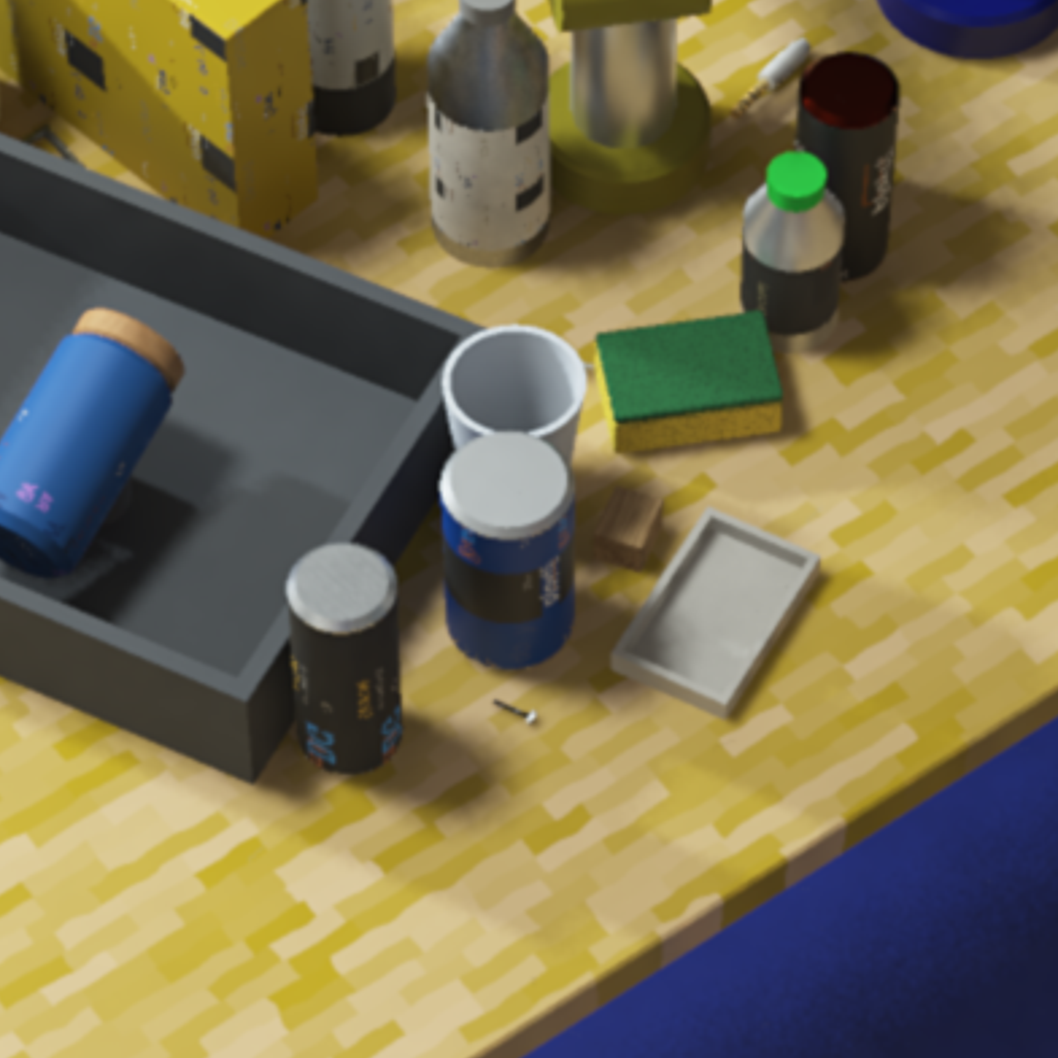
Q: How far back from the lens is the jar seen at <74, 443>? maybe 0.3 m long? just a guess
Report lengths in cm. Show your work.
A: Real size ≈ 13.8 cm
Endpoints: (4, 559), (144, 328)
Size in pixels = √((144 − 4)² + (559 − 328)²) = 270 px
Focal length ≈ 5280 px
Distance = focal length × real size ÷ size in pixels = 5280 × 13.8 ÷ 270 = 269.9 cm
